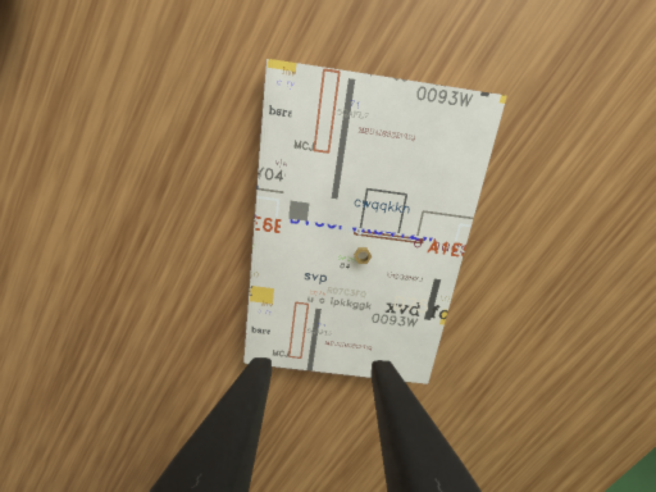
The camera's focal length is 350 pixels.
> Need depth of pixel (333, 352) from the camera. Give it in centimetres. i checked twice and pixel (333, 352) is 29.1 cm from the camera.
29.1 cm
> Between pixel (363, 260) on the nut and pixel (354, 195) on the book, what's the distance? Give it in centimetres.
4.9 cm
